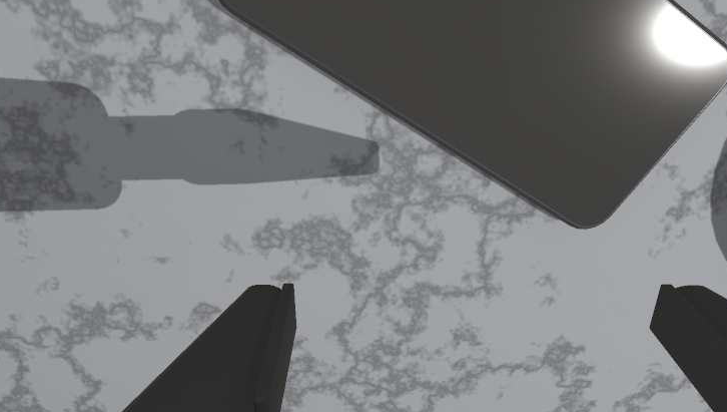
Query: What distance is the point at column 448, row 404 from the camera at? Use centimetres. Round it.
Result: About 22 centimeters
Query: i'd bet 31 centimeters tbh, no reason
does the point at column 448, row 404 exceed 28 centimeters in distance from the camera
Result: No
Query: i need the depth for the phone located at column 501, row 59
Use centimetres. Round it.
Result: About 16 centimeters
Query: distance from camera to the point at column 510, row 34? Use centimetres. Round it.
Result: About 16 centimeters
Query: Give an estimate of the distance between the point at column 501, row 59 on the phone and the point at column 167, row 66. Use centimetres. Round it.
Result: About 10 centimeters
